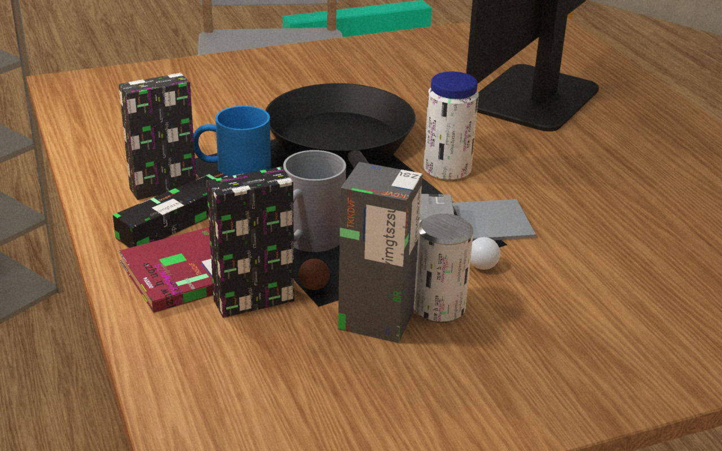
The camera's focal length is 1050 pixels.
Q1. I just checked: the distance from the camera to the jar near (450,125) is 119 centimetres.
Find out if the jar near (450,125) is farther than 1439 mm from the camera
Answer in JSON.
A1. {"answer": false}

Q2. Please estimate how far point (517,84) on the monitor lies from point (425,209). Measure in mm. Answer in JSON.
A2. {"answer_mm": 393}

